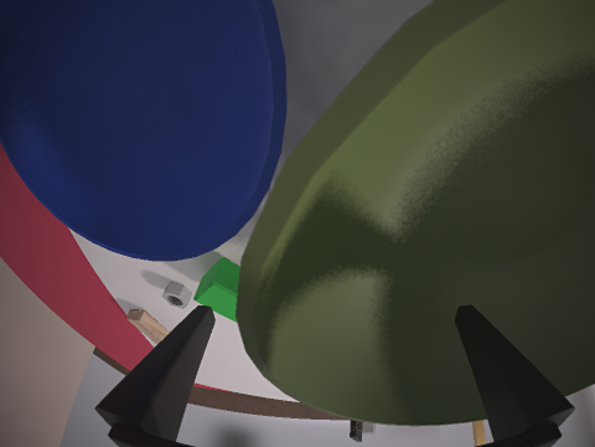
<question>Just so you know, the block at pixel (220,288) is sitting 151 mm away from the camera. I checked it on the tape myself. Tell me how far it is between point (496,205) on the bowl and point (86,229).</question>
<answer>~186 mm</answer>
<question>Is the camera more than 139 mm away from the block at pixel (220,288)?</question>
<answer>Yes</answer>
